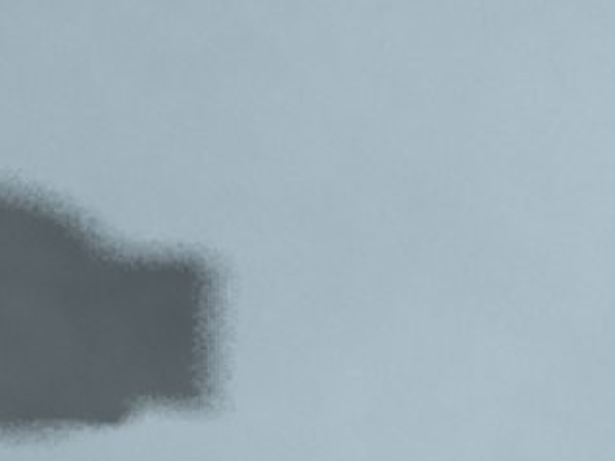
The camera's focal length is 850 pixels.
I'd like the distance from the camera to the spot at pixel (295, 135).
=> 4.2 inches
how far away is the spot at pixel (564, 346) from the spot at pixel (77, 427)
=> 2.7 inches
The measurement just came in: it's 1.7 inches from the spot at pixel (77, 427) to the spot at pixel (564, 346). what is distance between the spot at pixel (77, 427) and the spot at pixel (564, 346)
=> 1.7 inches
